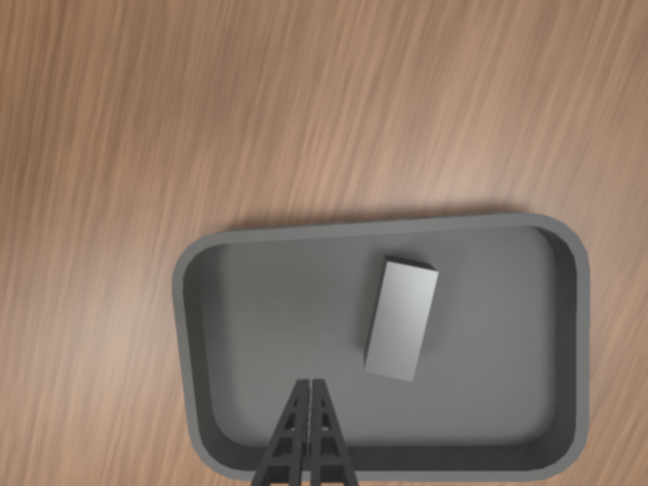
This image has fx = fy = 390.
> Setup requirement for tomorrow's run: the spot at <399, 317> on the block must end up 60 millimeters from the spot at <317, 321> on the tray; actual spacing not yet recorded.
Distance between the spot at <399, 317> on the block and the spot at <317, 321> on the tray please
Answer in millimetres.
64 millimeters
